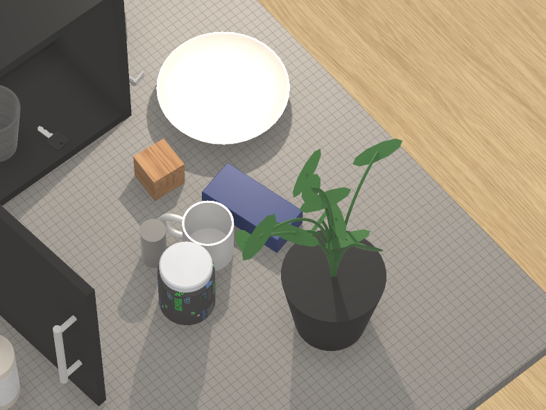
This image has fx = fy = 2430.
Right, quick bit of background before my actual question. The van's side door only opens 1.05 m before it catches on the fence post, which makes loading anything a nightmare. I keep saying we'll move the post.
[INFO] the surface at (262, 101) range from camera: 3.52 m
